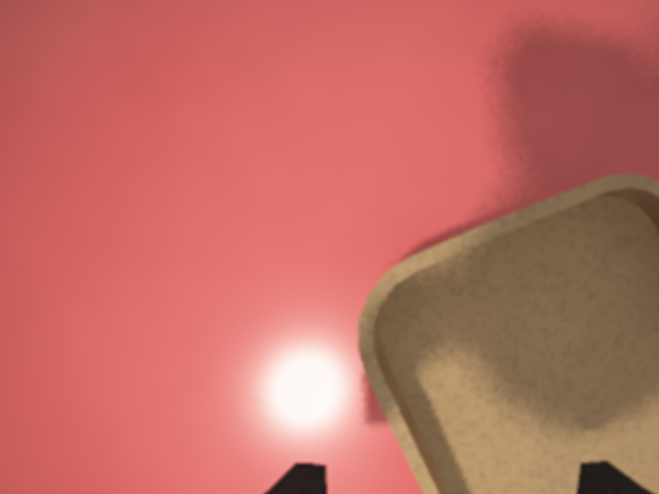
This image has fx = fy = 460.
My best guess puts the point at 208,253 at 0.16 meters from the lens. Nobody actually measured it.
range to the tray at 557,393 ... 0.12 meters.
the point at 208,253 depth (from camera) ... 0.15 meters.
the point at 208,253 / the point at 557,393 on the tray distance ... 0.12 meters.
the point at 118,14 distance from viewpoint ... 0.16 meters.
